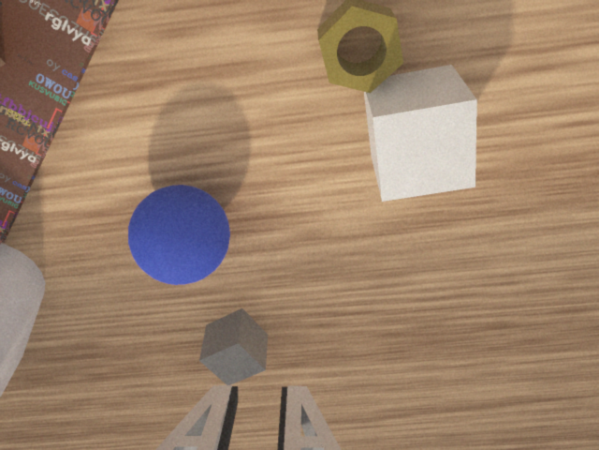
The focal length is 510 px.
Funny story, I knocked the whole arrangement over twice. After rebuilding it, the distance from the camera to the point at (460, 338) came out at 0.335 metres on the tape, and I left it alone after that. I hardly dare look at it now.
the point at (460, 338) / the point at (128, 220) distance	0.219 metres
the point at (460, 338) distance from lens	0.335 metres
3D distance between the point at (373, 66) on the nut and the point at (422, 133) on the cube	0.038 metres
